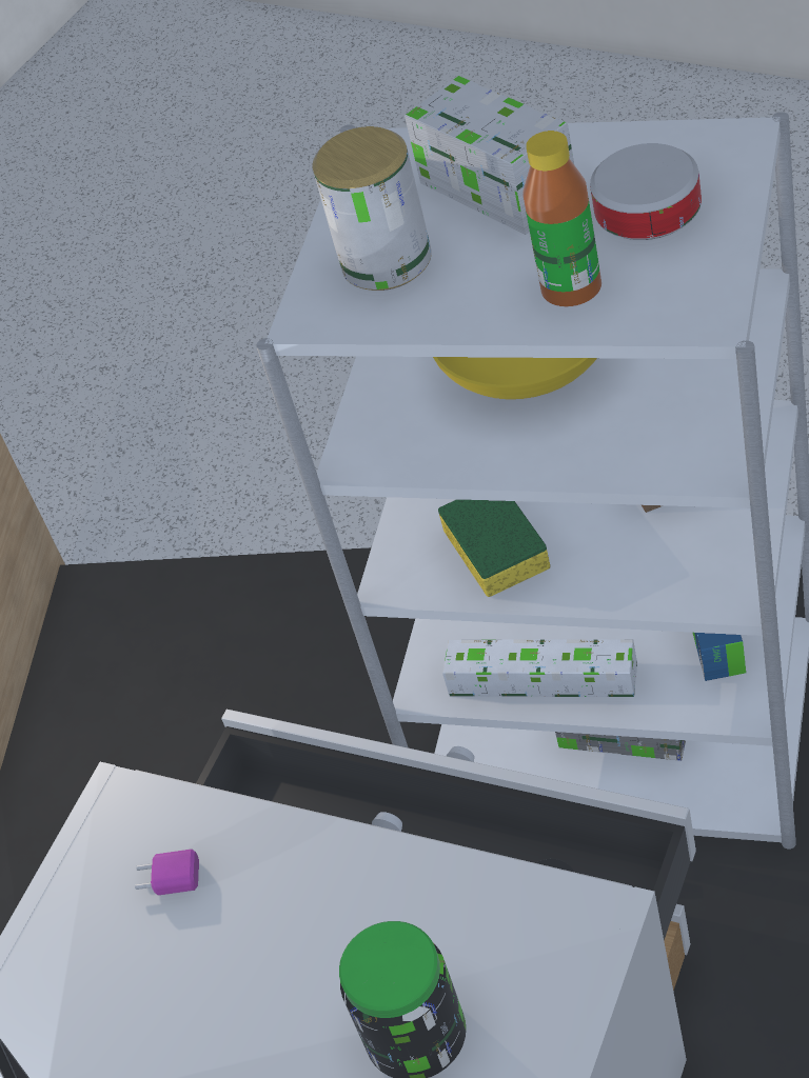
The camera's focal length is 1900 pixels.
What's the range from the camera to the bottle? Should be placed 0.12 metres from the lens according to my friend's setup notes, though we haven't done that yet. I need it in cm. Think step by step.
True size ~ 4.6 cm
Opposite edges: (528, 223), (589, 213)
Apparent size = sqrt((589 - 528)**2 + (223 - 213)**2) = 62 px
Distance = focal length * true size / apparent size = 1900 * 4.6 / 62 = 141.0 cm
